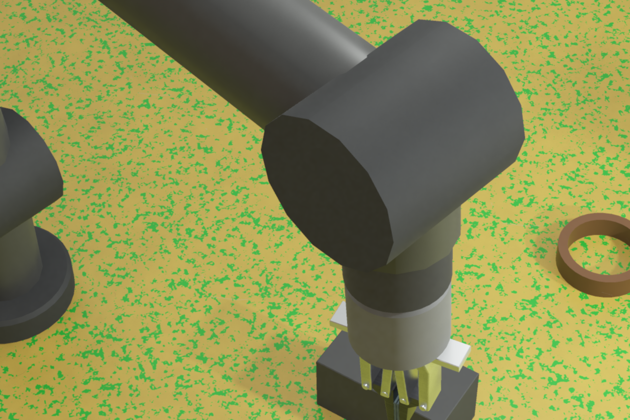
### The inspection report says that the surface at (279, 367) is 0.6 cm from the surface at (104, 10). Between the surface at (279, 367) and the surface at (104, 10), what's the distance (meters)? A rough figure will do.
0.6 cm can't be right. It looks like about 0.6 metres.

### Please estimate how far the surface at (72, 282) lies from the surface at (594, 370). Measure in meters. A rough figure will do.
approx. 0.5 metres

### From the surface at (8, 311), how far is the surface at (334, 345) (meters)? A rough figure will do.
approx. 0.3 metres

